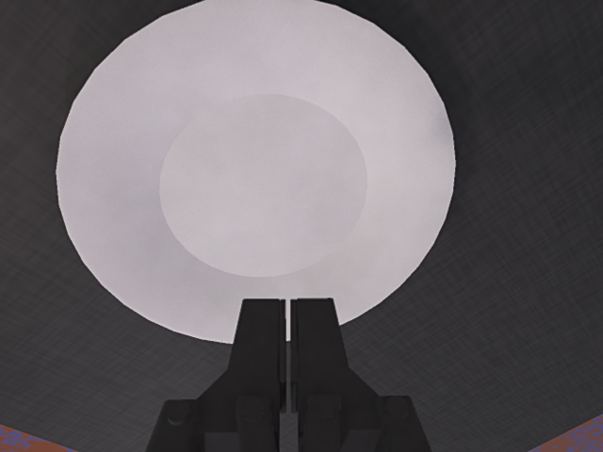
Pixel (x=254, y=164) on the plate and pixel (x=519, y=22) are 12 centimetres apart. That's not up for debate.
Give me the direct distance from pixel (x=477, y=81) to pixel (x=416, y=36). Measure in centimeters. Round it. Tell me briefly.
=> 3 centimetres
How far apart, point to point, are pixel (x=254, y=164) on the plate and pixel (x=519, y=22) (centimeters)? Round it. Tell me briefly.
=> From what you told me, 12 centimetres.
